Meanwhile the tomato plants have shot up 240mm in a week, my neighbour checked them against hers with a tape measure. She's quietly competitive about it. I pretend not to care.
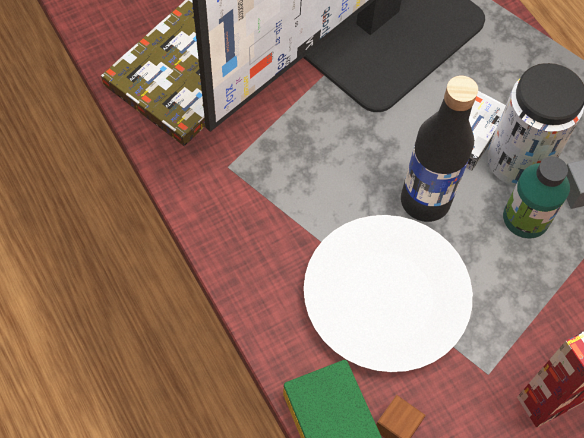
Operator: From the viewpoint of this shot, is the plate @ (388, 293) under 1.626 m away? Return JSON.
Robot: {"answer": true}
